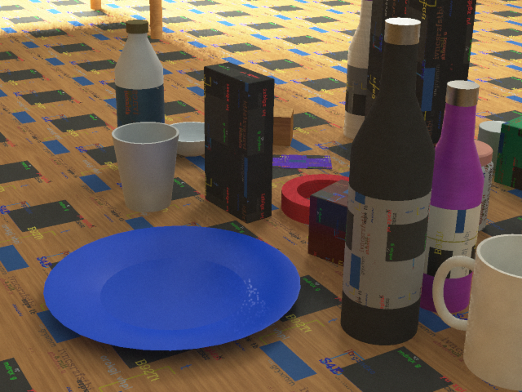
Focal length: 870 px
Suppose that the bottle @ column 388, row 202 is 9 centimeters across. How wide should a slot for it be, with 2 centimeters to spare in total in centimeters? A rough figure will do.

11 centimeters

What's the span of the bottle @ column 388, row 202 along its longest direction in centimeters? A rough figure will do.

37 centimeters

